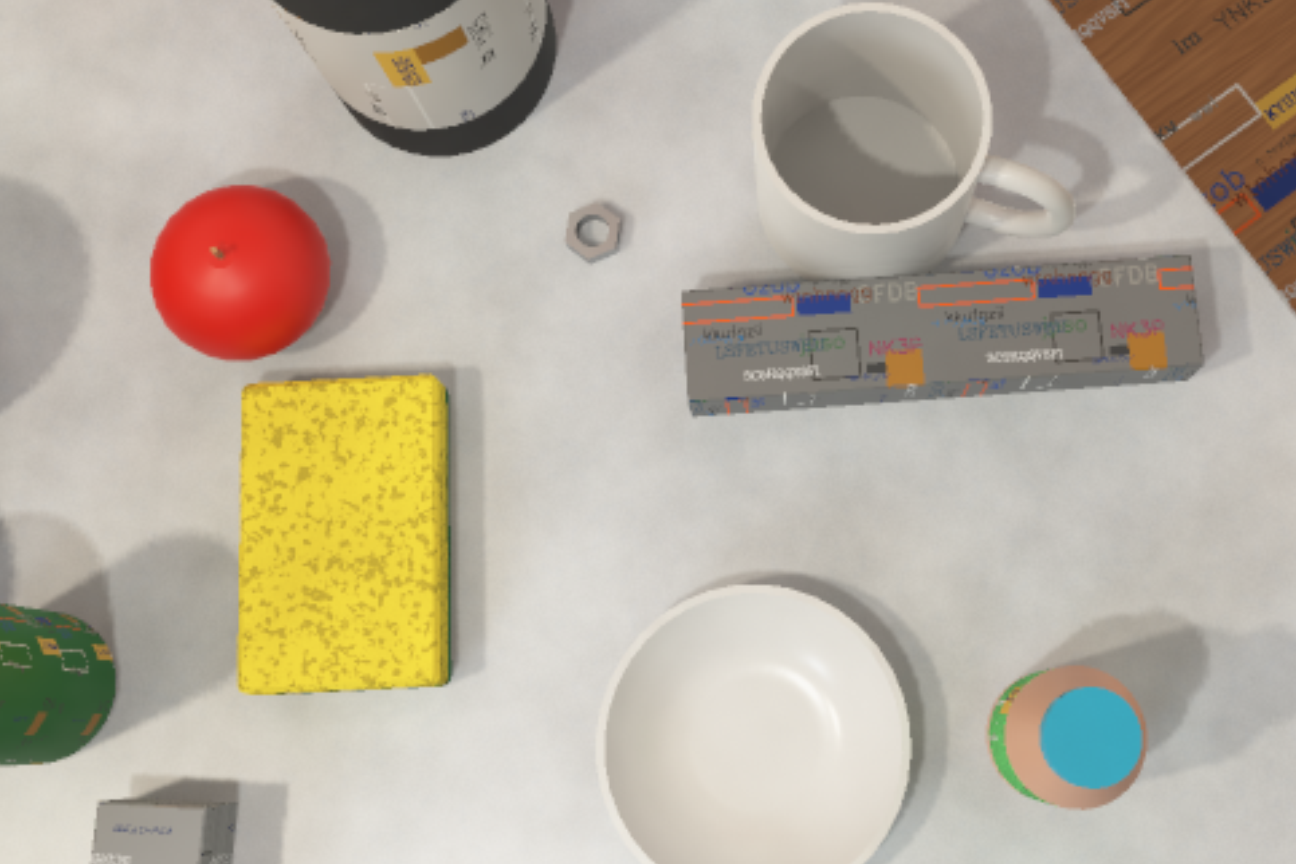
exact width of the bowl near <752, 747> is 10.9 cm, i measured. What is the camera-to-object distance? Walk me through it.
Actual span = 10.9 cm (as stated)
Edges: (639, 859), (865, 634)
Span in pixels = √((865 − 639)² + (859 − 634)²) = 319 px
Focal length ≈ 2210 px
Distance = focal length × actual span ÷ span in pixels = 2210 × 10.9 ÷ 319 = 75.5 cm
